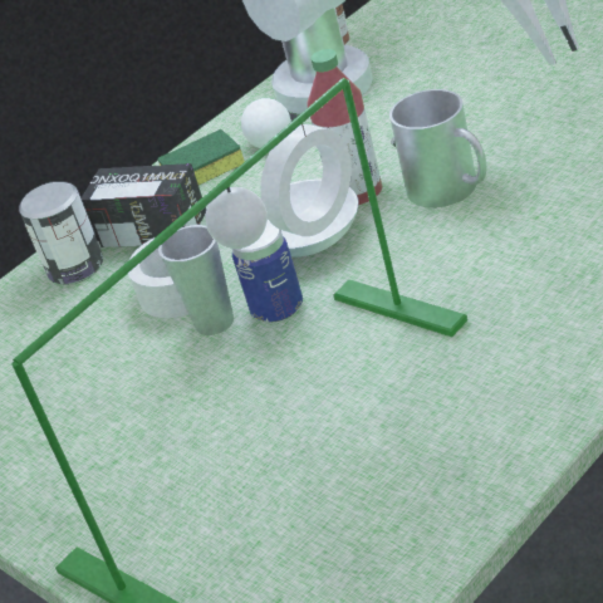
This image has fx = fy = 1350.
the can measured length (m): 0.12
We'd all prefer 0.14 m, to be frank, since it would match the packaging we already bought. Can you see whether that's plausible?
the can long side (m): 0.12
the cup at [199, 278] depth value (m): 1.47
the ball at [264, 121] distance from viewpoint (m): 1.77
